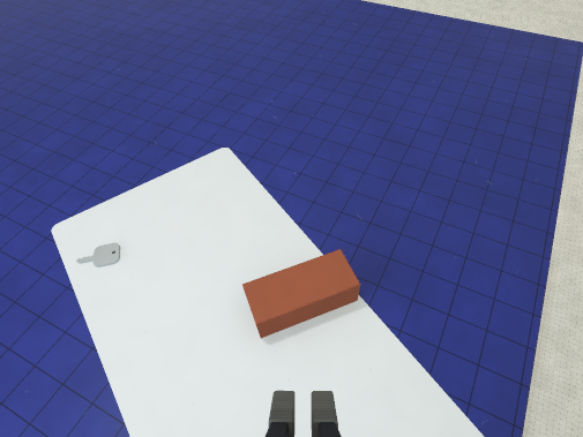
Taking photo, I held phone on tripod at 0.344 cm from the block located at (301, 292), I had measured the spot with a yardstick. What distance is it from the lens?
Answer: Roughly 0.344 m. The 0.344 cm figure must have the wrong number or unit.
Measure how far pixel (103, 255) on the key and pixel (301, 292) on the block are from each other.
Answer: about 0.233 m
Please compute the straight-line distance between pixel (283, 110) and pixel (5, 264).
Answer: about 0.402 m
